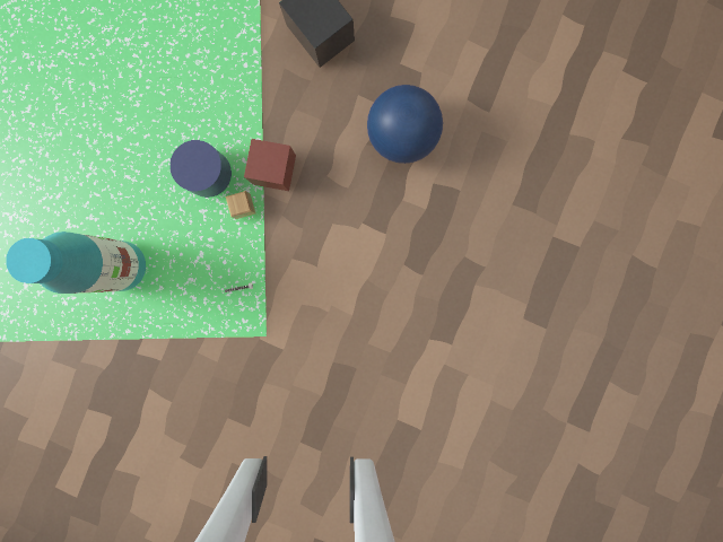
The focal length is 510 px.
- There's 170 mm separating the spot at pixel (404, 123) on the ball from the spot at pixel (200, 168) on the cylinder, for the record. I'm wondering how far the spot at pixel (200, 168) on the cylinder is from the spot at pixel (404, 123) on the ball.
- Straight-line distance, the spot at pixel (404, 123) on the ball to the spot at pixel (200, 168) on the cylinder: 170 mm.
